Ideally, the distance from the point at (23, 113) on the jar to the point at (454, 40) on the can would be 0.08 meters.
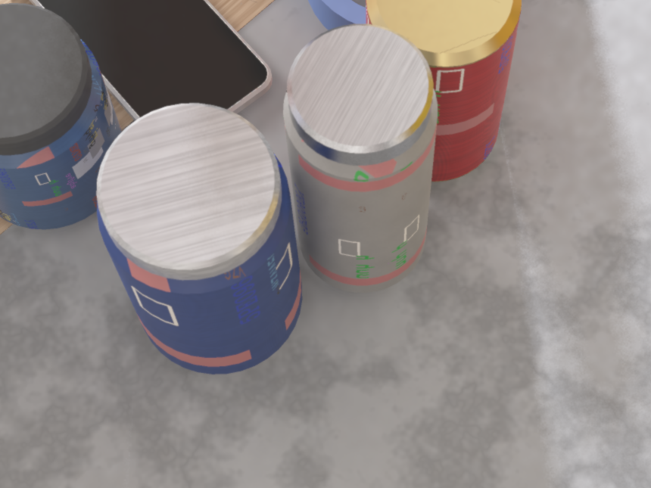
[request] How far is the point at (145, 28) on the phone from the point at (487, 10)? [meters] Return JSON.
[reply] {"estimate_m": 0.21}
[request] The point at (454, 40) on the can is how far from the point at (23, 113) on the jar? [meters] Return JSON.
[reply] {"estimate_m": 0.19}
